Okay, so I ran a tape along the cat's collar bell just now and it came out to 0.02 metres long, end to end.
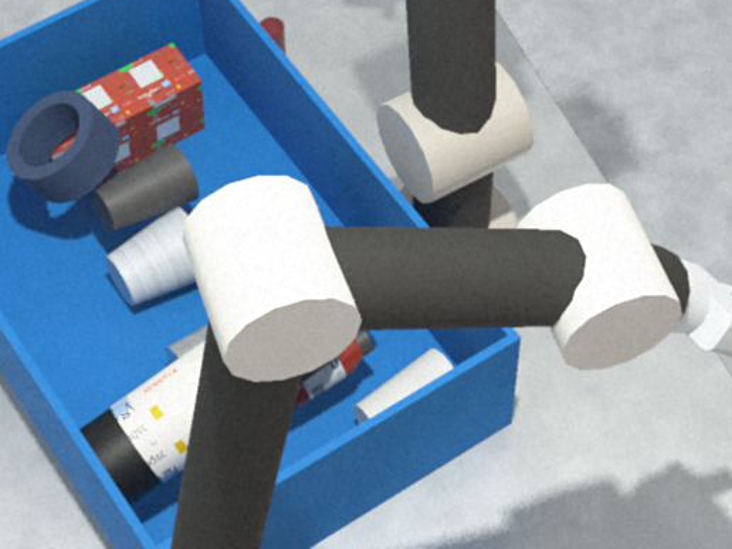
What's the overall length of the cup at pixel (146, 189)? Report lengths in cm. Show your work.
Depth: about 194.1 cm
Edge pixels: (97, 214), (191, 167)
Size in the image = sqrt((191 - 97)^2 + (214 - 167)^2) = 105 px
Focal length: about 1890 px
True size = depth * size in the image / focal length = 194.1 * 105 / 1890 = 10.8 cm
